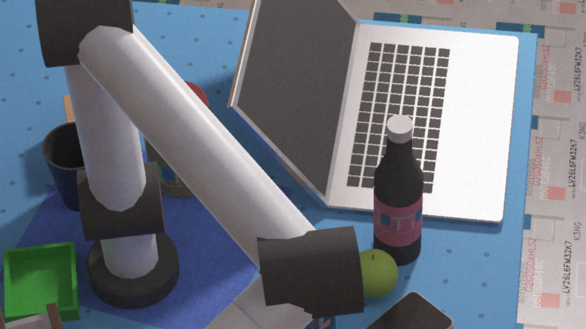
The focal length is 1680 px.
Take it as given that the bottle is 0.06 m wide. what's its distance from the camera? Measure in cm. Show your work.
Actual size = 6.0 cm, as given
Edges: (373, 190), (423, 190)
Size in the image = 423 − 373 = 50 px
Depth = focal length × actual size / size in the image = 1680 × 6.0 / 50 = 201.6 cm
